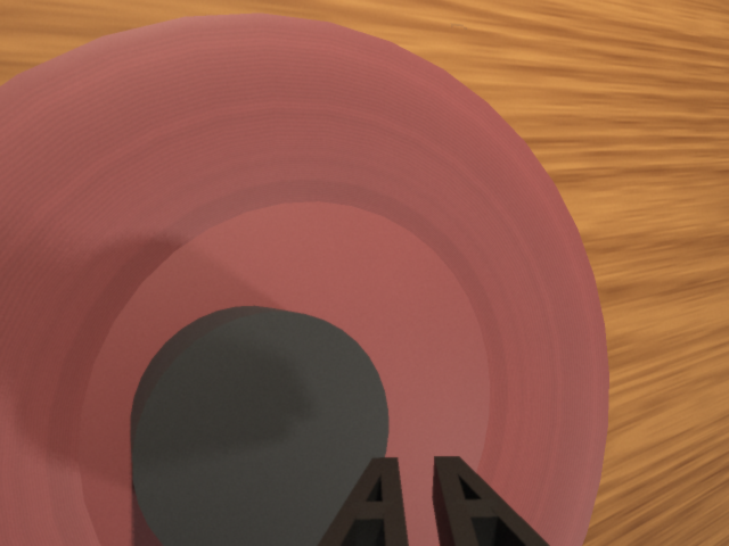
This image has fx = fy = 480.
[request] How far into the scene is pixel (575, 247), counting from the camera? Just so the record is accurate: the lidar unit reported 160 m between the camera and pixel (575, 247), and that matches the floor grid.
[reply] About 160 millimeters, going by the photo. Is 160 m a typo?
